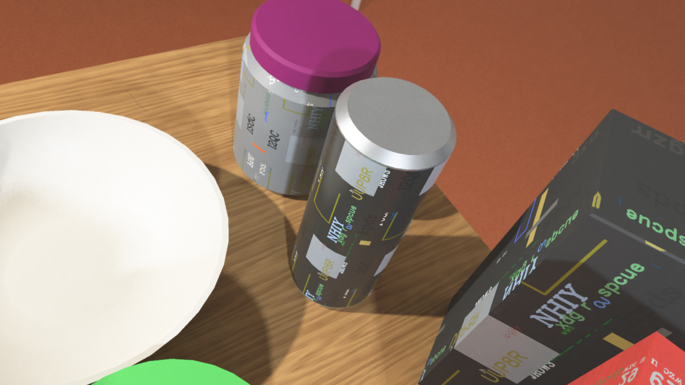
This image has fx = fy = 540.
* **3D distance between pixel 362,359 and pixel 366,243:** 3 inches
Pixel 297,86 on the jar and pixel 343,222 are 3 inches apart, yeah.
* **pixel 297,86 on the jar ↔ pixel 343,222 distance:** 3 inches
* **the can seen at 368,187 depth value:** 8 inches
